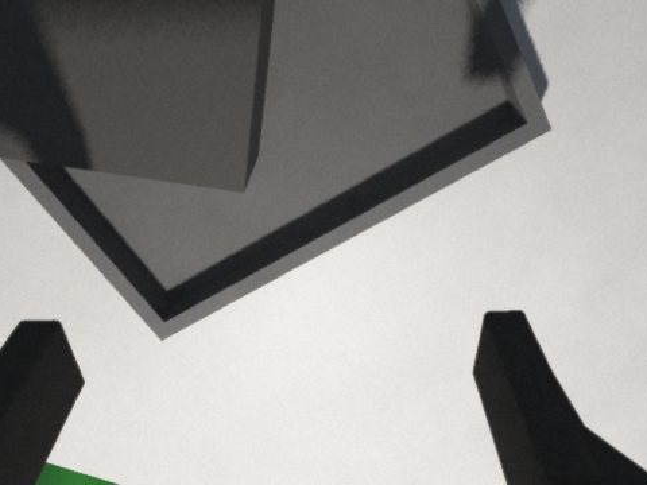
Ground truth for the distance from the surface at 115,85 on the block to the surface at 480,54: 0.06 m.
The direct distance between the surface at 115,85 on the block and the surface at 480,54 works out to 0.06 m.
